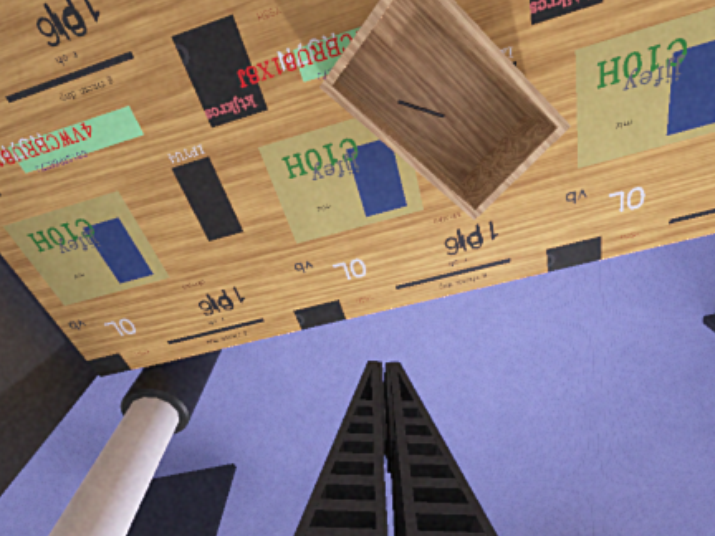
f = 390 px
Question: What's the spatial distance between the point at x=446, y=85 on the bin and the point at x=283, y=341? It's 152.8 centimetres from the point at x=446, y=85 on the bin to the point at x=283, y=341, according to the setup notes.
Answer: 152.8 centimetres

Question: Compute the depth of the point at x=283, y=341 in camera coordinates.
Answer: 177.1 centimetres

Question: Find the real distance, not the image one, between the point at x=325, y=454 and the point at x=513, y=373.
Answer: 108.5 centimetres

